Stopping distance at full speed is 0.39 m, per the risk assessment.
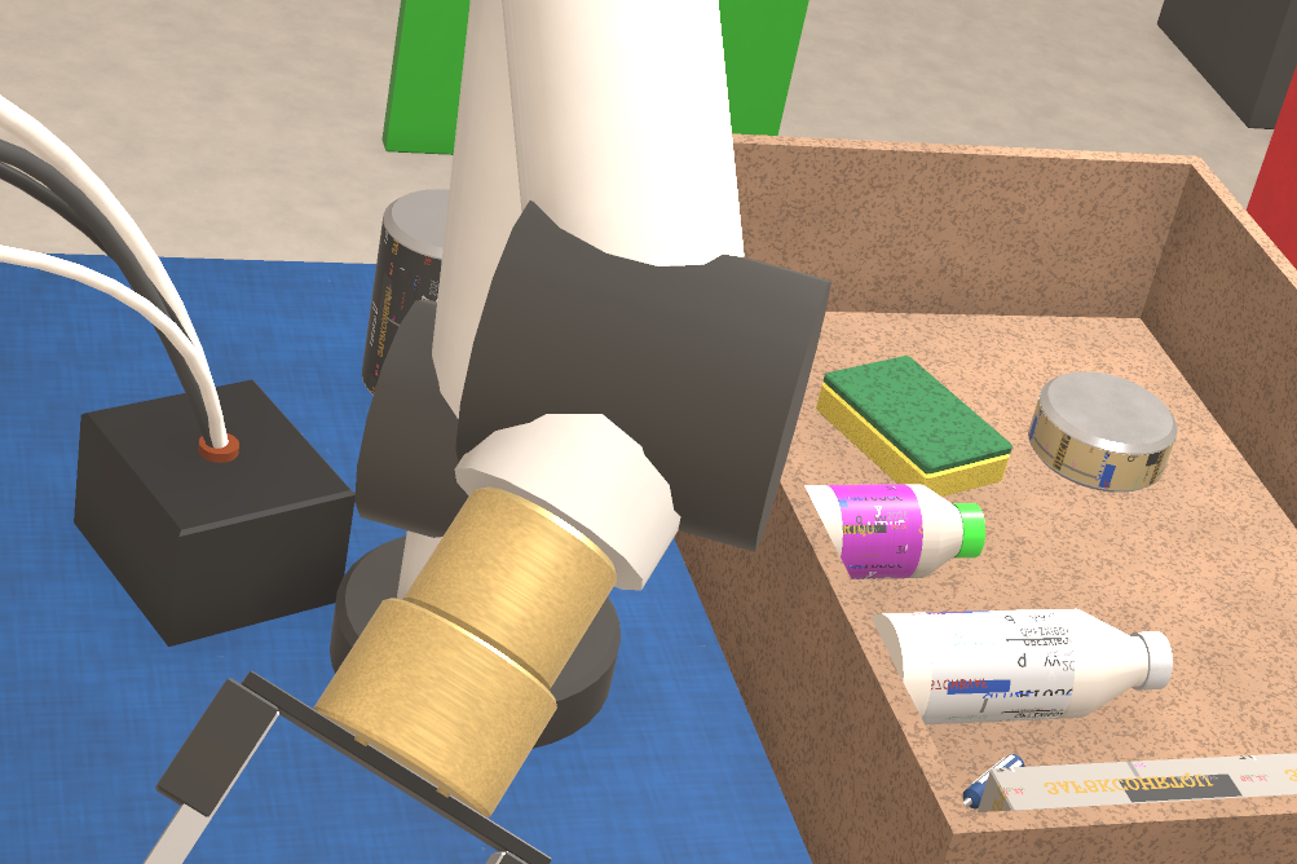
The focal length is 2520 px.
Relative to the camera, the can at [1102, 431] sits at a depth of 1.48 m.
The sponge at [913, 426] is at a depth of 1.45 m.
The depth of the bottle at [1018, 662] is 1.25 m.
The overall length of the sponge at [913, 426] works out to 0.11 m.
